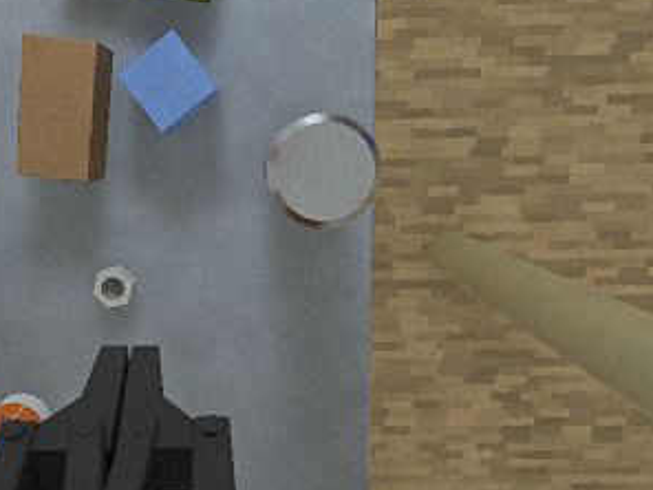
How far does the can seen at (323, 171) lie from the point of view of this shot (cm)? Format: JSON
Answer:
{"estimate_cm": 25.2}
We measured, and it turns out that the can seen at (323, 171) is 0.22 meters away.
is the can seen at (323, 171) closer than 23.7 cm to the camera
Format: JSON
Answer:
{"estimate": true}
